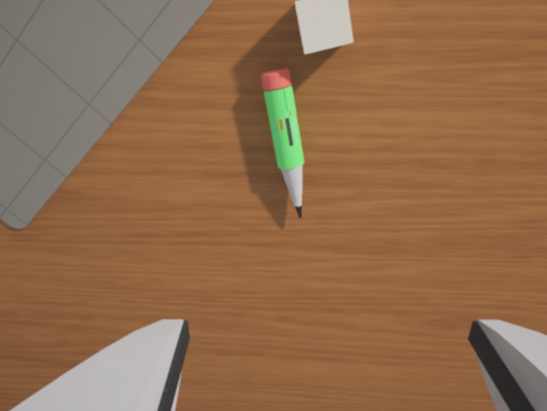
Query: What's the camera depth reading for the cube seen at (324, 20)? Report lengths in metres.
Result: 0.204 meters
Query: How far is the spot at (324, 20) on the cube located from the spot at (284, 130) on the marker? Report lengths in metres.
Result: 0.063 meters
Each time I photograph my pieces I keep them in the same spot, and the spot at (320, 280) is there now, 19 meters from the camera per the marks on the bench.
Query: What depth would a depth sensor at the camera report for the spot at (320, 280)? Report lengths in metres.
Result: Roughly 0.299 meters. The 19 meters figure must have the wrong number or unit.
